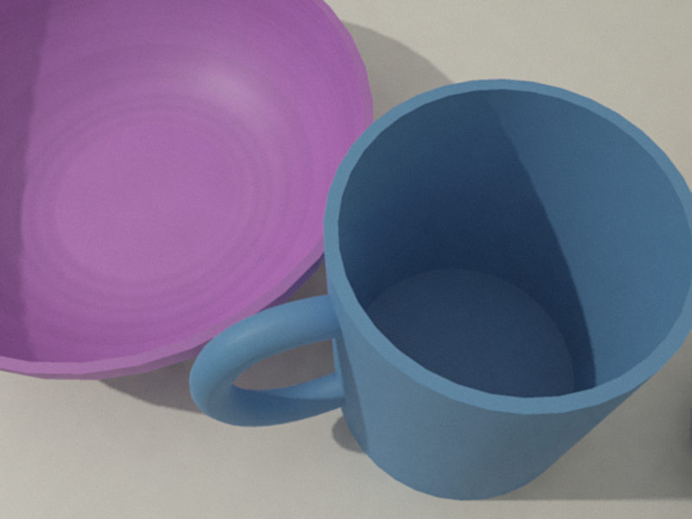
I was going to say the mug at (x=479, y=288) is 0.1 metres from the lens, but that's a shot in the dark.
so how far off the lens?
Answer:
0.245 metres
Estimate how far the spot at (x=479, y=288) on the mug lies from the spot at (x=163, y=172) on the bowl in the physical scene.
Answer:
0.12 metres
